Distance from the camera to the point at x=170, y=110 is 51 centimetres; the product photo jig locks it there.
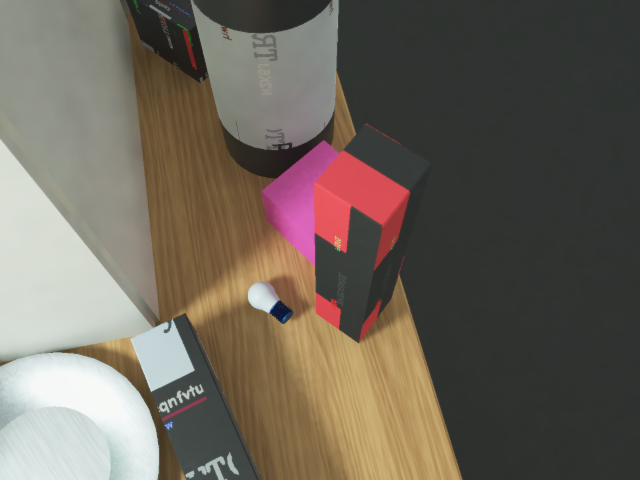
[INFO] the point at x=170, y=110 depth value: 51 centimetres
